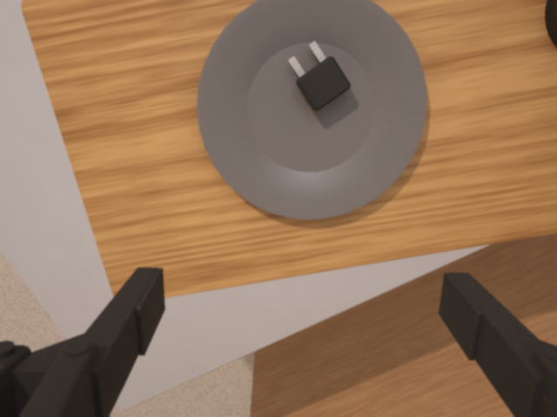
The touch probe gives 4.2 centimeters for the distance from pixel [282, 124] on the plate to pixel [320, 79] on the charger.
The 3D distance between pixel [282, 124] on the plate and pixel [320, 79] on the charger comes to 4.2 centimeters.
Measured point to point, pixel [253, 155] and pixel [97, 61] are 12 centimeters apart.
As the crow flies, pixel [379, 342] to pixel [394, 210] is 38.2 centimeters.
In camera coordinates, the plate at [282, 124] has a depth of 31.4 centimeters.
